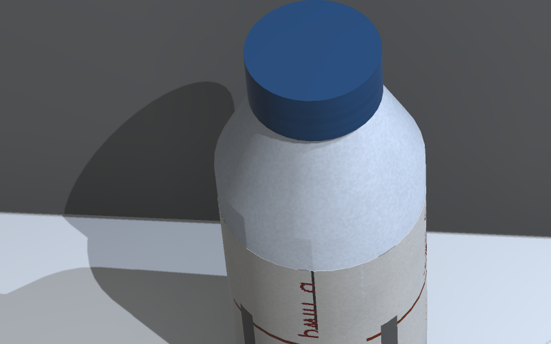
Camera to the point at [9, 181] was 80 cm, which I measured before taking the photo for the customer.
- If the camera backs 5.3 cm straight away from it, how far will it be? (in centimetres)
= 85.3
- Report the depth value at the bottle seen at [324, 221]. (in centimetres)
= 65.6
